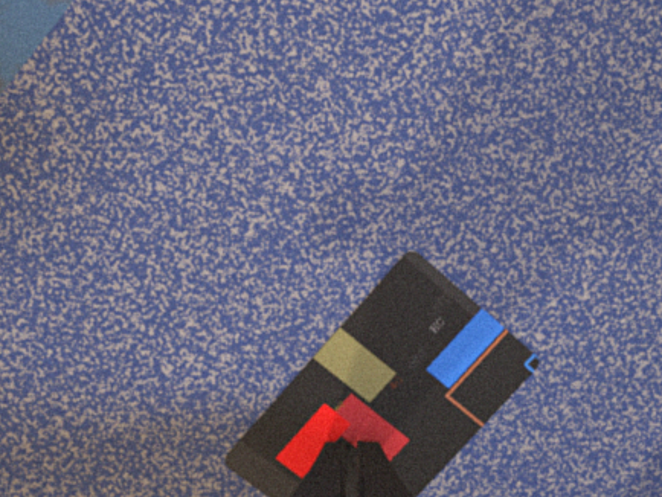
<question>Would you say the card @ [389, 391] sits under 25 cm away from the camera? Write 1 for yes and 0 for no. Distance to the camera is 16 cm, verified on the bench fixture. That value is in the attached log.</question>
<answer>1.</answer>
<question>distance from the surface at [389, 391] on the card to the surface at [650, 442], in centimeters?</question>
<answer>8.9 cm</answer>
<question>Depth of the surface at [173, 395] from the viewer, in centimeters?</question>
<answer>It's 16.1 cm away.</answer>
